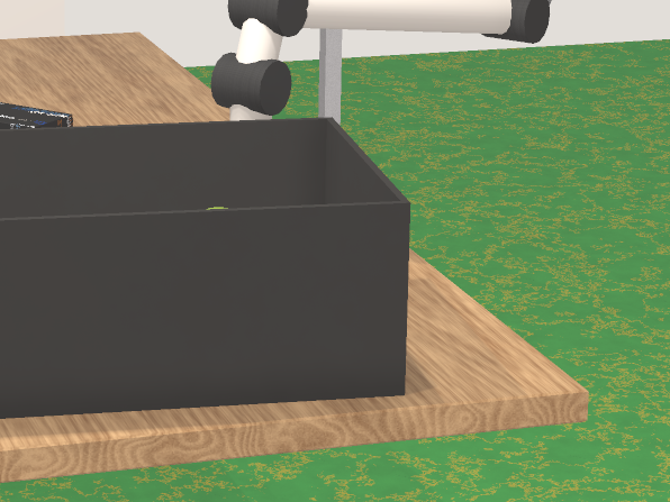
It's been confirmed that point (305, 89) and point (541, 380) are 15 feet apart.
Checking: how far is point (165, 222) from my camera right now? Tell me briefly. Depth: 6.4 feet.
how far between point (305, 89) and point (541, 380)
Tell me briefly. Using the given value, 15 feet.
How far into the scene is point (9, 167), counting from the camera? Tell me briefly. 7.2 feet from the camera.
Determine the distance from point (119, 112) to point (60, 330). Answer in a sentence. I get 3.5 feet.
